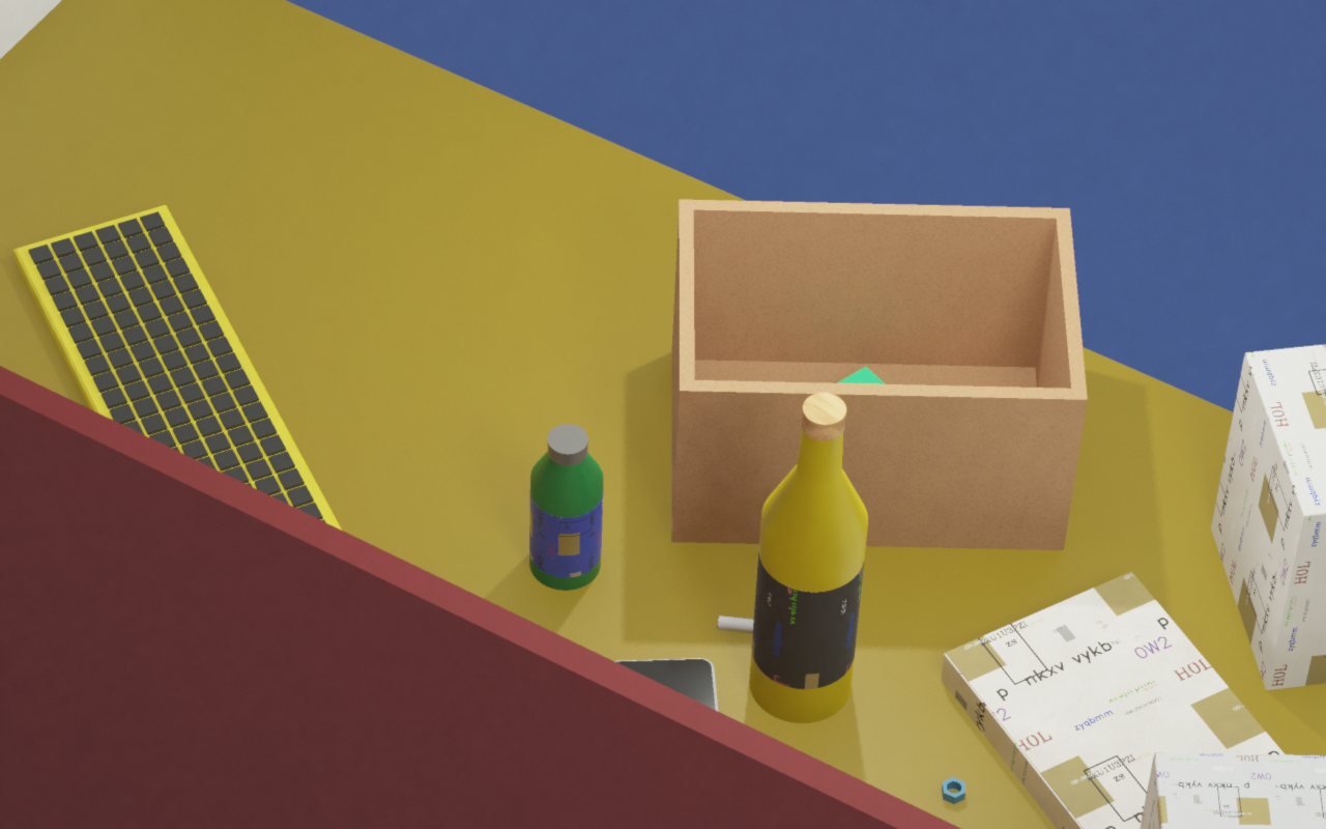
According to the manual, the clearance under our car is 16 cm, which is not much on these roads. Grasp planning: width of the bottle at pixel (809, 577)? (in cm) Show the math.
Distance ≈ 299.1 cm
Opposite edges: (758, 553), (863, 562)
Size in pixels = √((863 - 758)² + (562 - 553)²) = 105 px
Focal length ≈ 4210 px
Actual size = distance × size in pixels / focal length = 299.1 × 105 / 4210 = 7.5 cm
